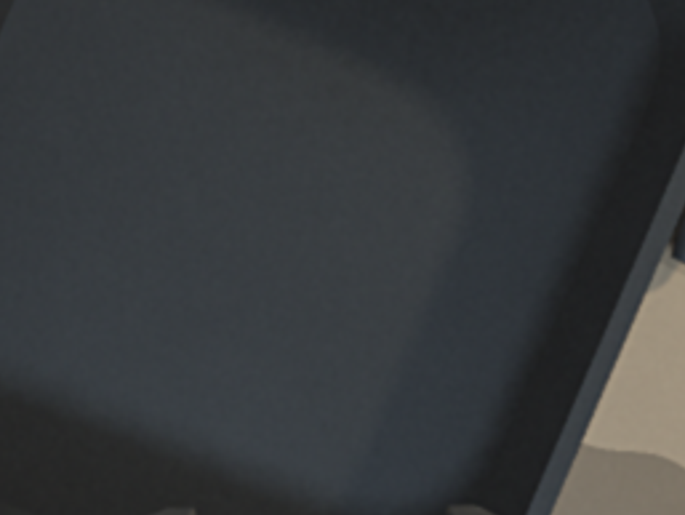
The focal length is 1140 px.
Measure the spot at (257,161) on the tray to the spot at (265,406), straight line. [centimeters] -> 4.7 centimetres
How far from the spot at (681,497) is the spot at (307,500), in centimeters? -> 7.7 centimetres
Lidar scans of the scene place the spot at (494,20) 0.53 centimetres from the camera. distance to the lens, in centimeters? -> About 21.8 centimetres, going by the photo. Is 0.53 centimetres a typo?
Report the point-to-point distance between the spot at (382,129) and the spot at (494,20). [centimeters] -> 3 centimetres
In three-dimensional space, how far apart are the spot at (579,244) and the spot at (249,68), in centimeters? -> 7.2 centimetres
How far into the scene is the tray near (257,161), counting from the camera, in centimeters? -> 21.6 centimetres
